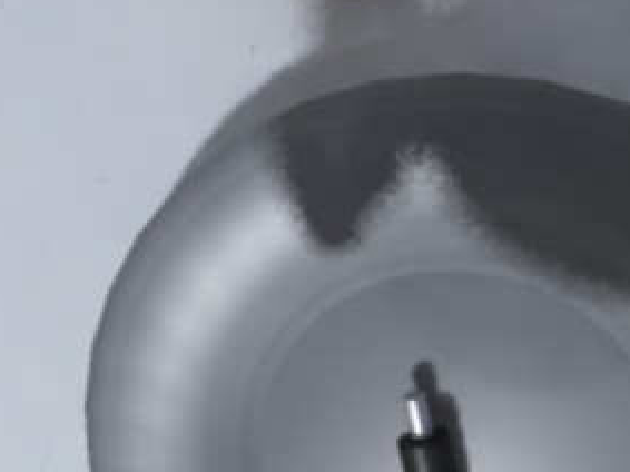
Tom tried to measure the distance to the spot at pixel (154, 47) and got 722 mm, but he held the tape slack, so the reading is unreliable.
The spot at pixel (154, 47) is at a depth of 165 mm.
